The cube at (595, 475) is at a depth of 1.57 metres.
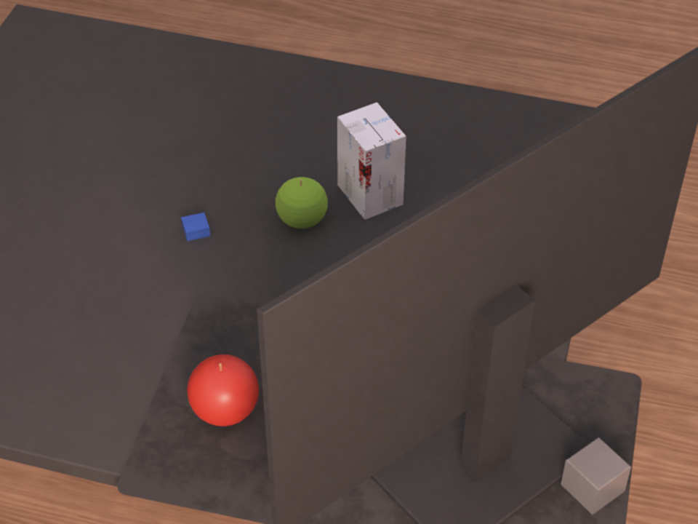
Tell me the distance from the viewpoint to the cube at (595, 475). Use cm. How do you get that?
Depth = 157.0 cm (from the question)
There's nothing to calculate: the depth is 157.0 cm.
